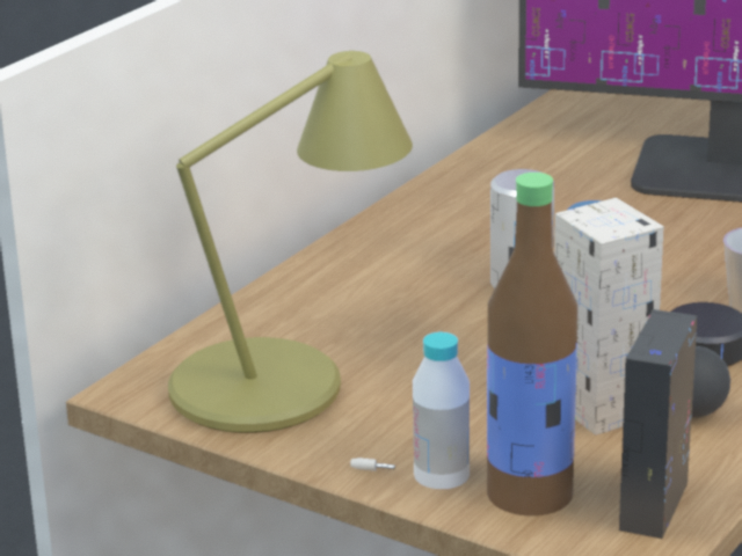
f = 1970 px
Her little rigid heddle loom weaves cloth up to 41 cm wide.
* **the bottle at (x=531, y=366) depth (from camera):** 164 cm
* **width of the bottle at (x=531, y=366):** 7 cm
